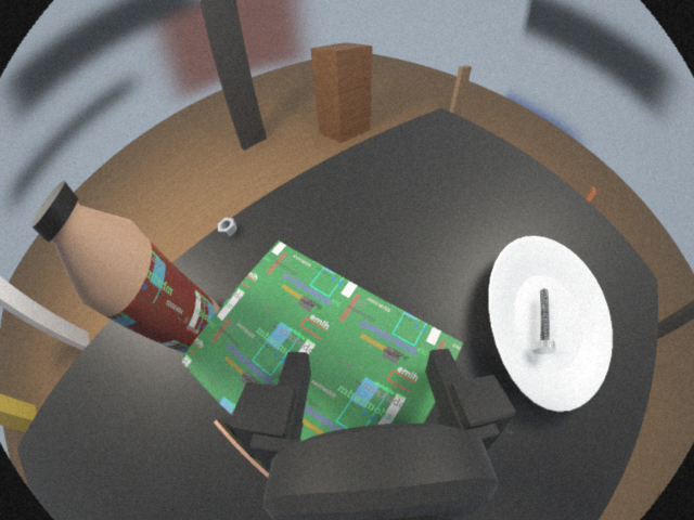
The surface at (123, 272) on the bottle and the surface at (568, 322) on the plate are 371 mm apart.
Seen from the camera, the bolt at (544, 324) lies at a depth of 167 mm.
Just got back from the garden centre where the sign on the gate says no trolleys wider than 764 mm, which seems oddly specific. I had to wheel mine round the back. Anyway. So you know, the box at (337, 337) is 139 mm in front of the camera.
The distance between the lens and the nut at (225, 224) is 255 mm.
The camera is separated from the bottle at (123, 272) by 90 mm.
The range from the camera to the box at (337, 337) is 139 mm.
